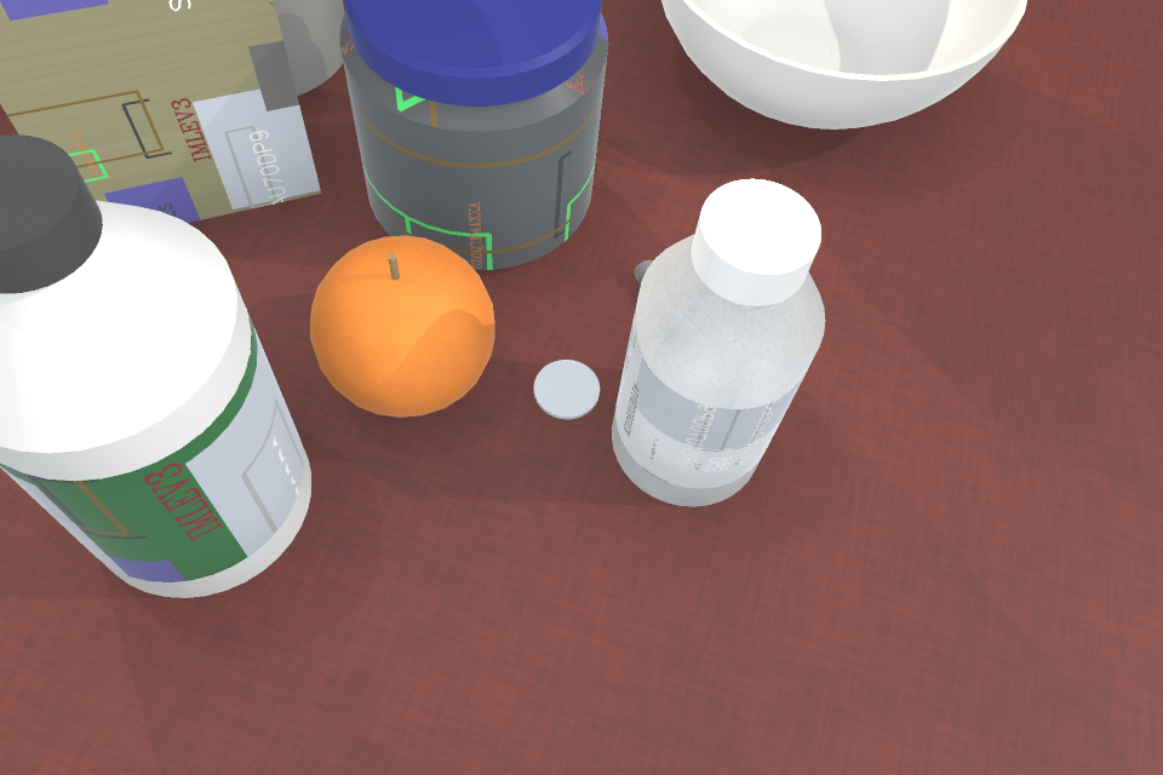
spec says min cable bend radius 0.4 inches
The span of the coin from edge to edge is 0.9 inches.
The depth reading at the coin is 13.3 inches.
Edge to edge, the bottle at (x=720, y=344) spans 1.9 inches.
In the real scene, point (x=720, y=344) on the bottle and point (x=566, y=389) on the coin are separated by 4 inches, point to point.
